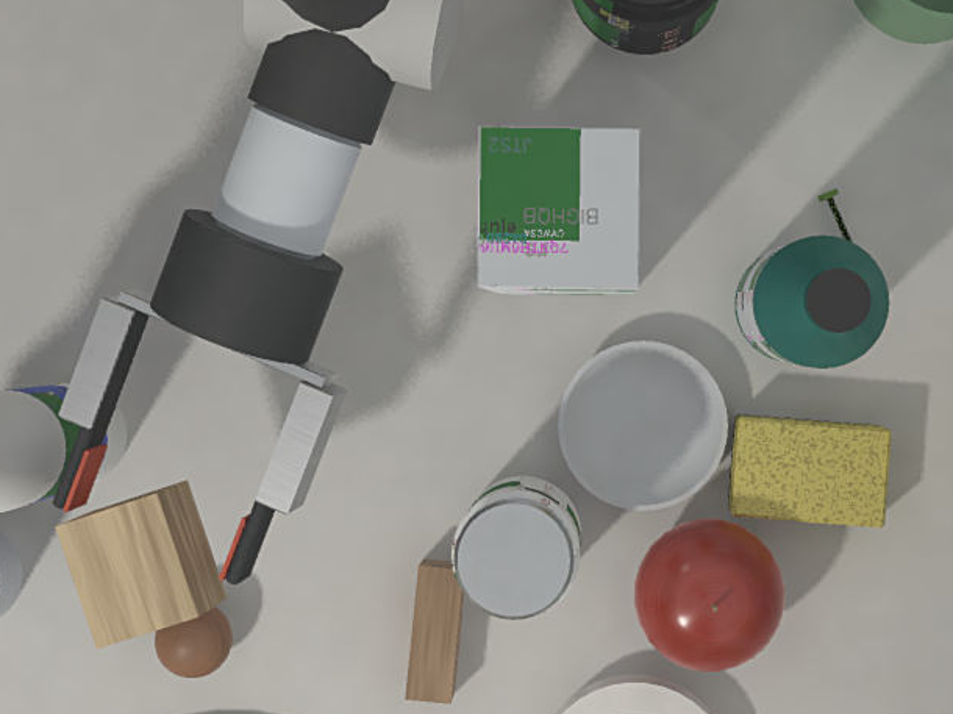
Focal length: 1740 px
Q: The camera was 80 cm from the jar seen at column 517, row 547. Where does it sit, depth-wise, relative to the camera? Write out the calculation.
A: Distance = 80.0 cm (given)
No estimate is needed, so the answer is 80.0 cm.
